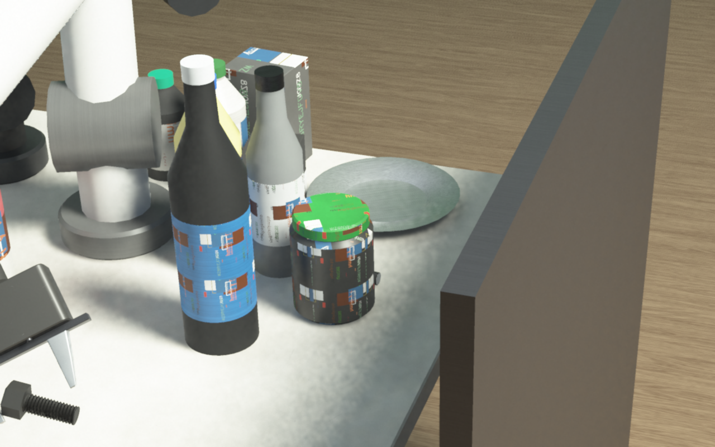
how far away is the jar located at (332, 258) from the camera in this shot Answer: 134 centimeters
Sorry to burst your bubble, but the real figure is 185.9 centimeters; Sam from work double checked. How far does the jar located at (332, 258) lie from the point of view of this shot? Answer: 185.9 centimeters
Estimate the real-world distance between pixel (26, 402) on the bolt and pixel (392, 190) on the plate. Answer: 92.6 centimeters
